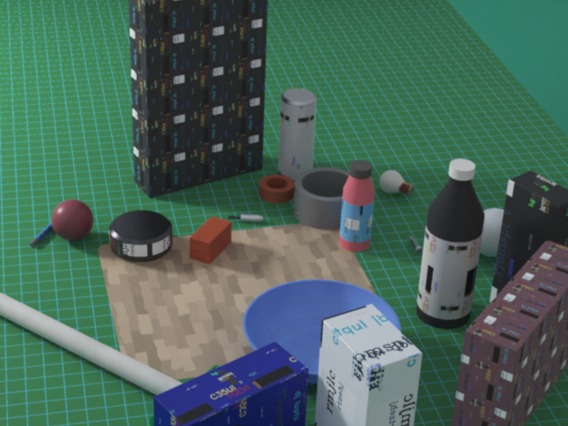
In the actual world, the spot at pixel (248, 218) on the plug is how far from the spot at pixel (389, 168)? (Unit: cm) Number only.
27.7
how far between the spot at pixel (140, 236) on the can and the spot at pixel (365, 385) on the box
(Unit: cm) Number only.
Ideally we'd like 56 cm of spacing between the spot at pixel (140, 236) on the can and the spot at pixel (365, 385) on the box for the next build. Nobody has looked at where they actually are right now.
51
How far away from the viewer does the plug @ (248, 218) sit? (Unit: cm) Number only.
168.2
